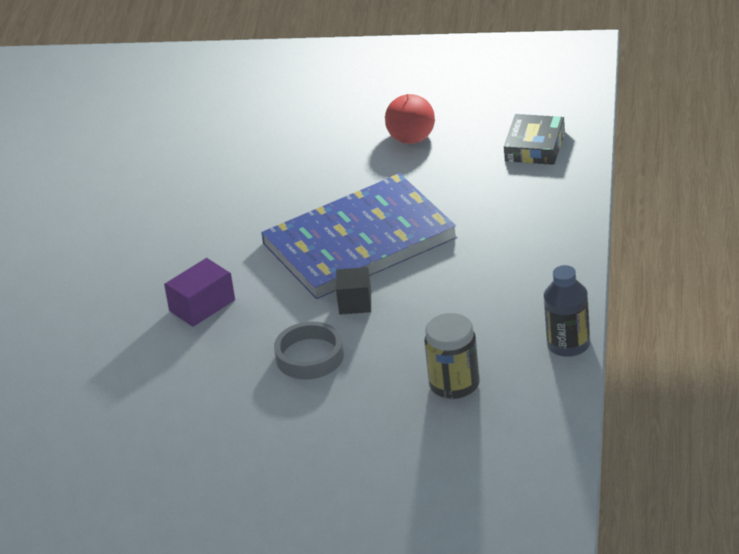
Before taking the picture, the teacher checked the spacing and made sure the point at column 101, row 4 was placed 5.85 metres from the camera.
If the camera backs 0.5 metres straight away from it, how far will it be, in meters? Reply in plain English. That would be 6.35 metres.
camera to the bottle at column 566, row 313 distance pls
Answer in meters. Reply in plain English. Along the camera's viewing axis, the bottle at column 566, row 313 is 3.42 metres out.
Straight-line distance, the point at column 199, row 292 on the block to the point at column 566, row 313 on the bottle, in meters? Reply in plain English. Straight-line distance, the point at column 199, row 292 on the block to the point at column 566, row 313 on the bottle: 0.51 metres.
